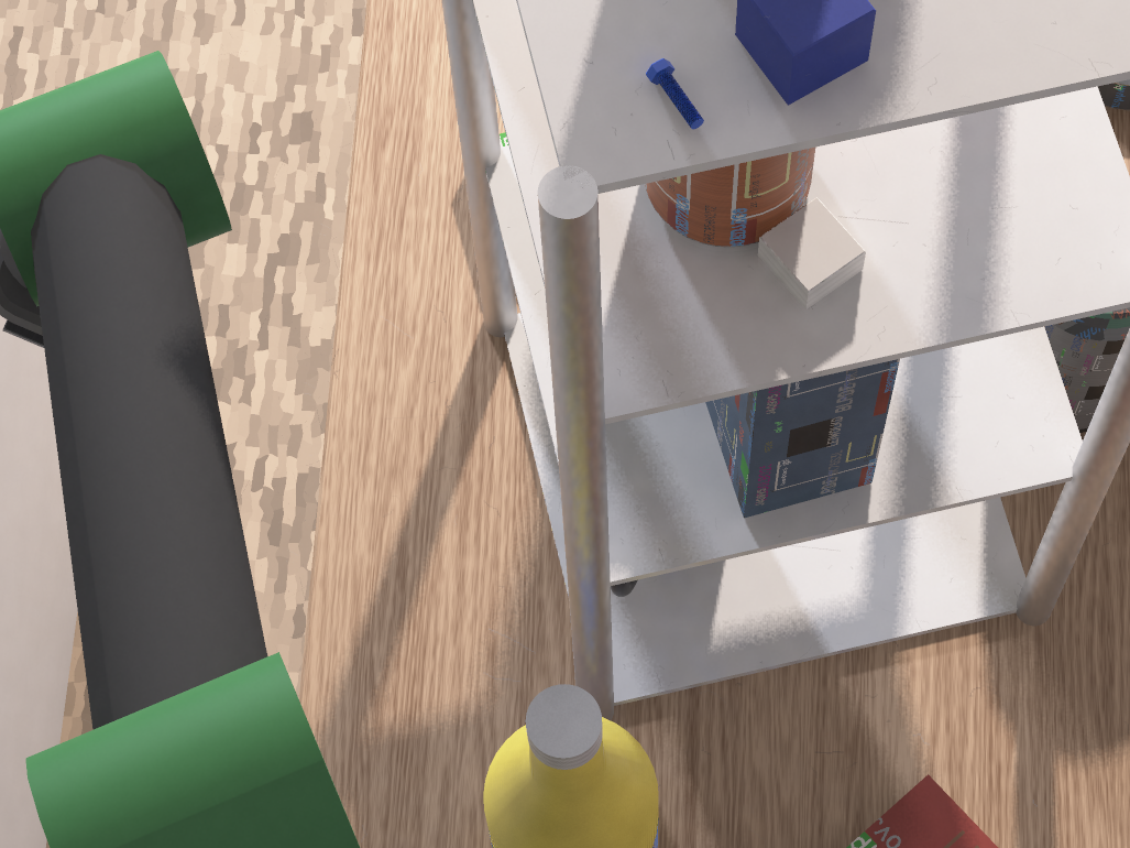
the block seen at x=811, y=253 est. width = 3.1 cm
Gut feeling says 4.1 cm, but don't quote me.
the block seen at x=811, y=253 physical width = 3.1 cm
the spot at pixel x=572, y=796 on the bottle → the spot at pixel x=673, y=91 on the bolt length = 35.5 cm
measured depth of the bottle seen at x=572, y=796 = 105.1 cm
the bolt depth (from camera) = 80.7 cm
